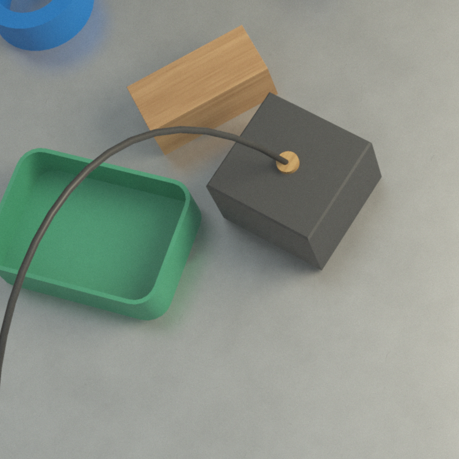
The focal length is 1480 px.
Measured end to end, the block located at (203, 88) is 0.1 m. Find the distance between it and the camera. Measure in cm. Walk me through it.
Physical size = 10.0 cm (as stated)
Edges: (145, 121), (261, 58)
Size in pixels = √((261 - 145)² + (121 - 58)²) = 132 px
Depth = focal length × physical size / size in pixels = 1480 × 10.0 / 132 = 112.1 cm
